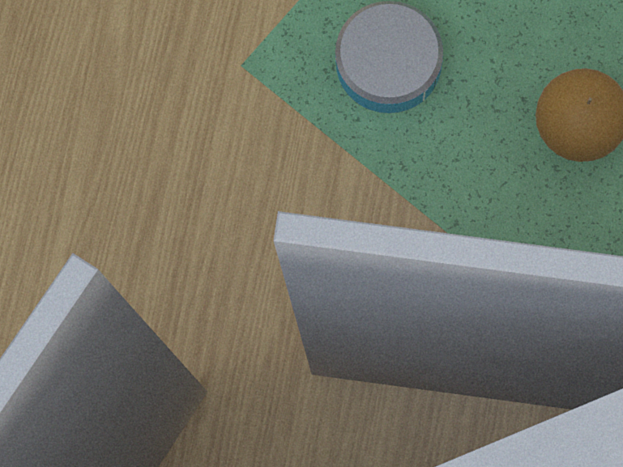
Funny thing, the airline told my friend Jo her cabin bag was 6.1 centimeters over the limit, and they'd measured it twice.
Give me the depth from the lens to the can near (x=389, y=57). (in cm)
125 centimeters.
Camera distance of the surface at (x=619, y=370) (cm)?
98 centimeters.
